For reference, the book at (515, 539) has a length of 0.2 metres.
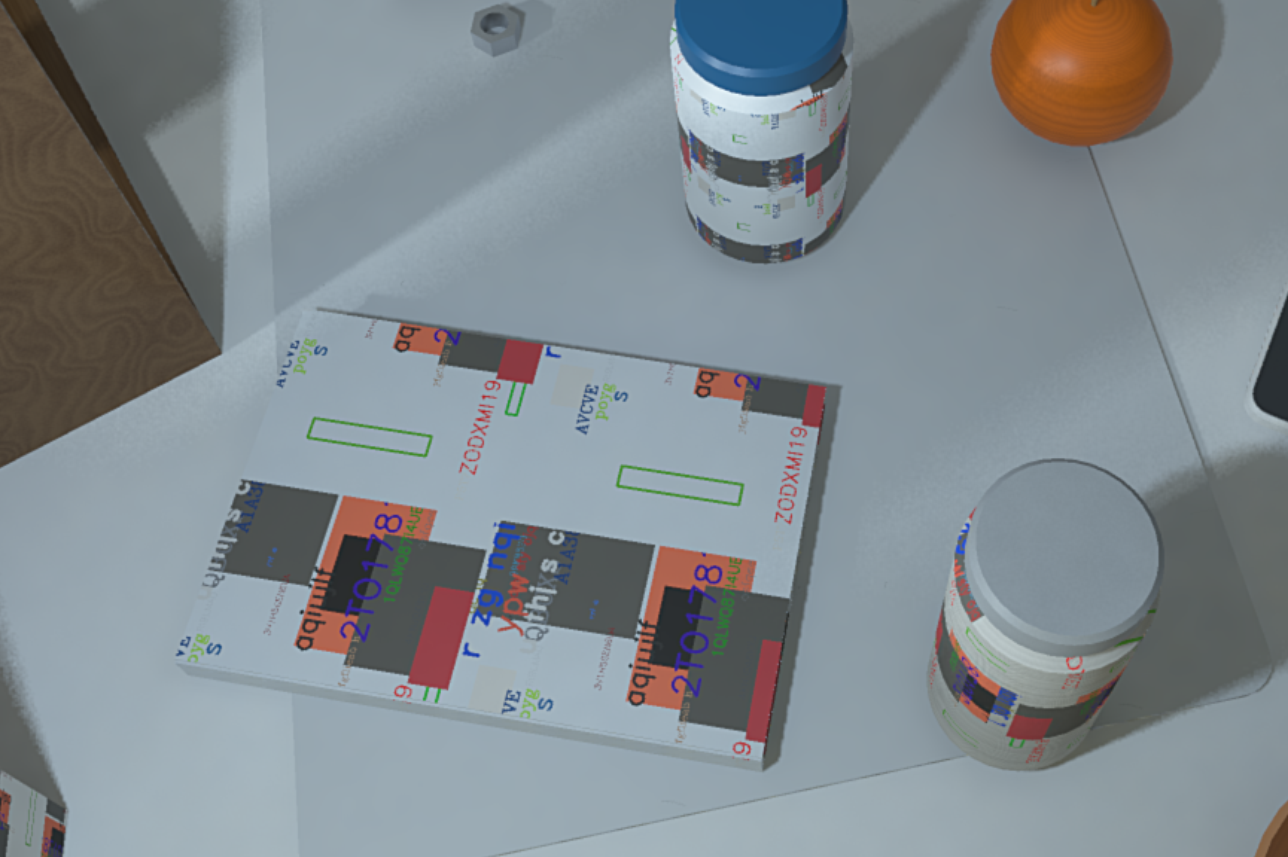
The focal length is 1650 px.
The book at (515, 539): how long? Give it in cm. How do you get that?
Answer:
Physical size ≈ 20.0 cm, as given
So the length is 20.0 cm.
